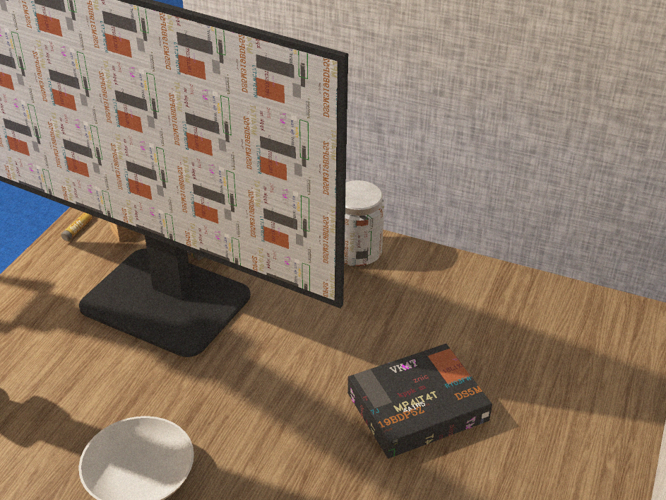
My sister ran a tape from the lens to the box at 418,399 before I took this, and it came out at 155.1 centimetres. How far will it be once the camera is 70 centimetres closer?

85.1 centimetres

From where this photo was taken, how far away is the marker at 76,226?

193.4 centimetres

